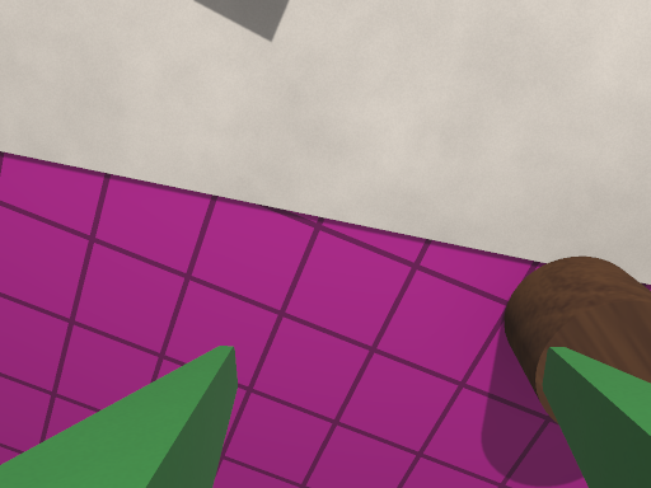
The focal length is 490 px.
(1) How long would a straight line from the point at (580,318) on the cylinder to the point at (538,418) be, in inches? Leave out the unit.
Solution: 3.7
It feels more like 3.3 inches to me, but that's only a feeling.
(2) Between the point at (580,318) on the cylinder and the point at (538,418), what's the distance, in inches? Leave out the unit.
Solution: 3.7
